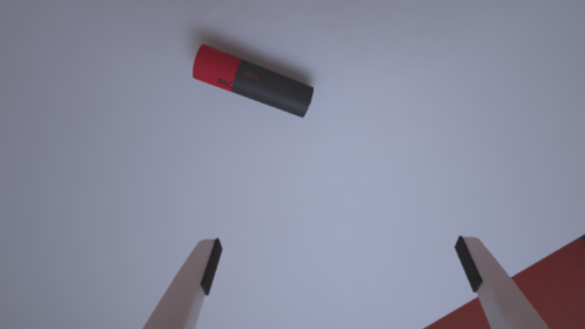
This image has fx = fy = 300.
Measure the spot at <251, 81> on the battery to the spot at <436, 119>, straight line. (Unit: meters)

0.131

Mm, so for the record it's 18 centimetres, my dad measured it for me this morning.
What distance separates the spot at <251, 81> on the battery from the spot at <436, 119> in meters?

0.18

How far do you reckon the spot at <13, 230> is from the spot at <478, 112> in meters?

0.589

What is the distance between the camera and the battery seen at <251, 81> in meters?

0.245

